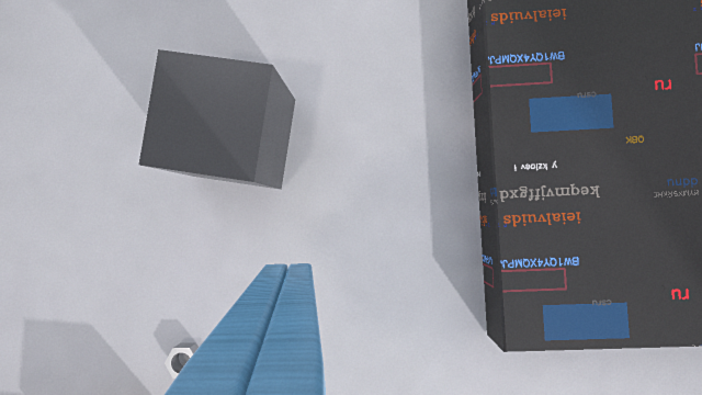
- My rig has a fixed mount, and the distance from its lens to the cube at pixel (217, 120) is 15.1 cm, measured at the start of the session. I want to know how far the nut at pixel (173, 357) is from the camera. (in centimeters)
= 18.9
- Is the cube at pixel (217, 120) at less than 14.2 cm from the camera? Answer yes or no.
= No.
